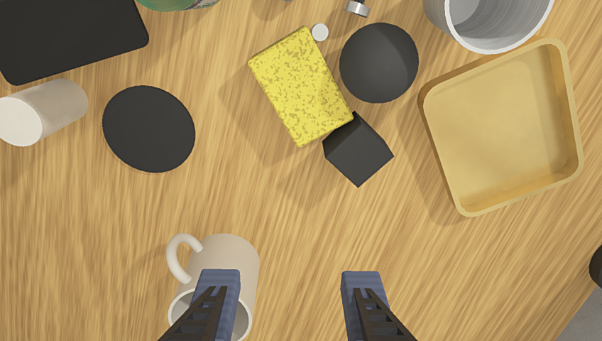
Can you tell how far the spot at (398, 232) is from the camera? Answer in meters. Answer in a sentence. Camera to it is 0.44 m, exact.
It's 0.44 m.
